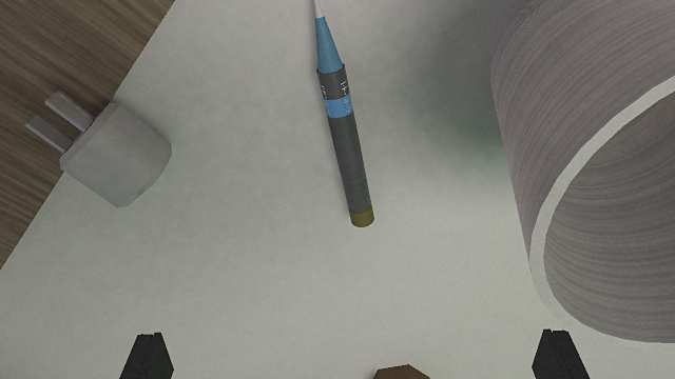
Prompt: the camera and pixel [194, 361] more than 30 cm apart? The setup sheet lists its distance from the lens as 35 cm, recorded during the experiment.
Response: yes

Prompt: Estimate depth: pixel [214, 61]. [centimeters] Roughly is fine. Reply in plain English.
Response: It's 22 cm away.

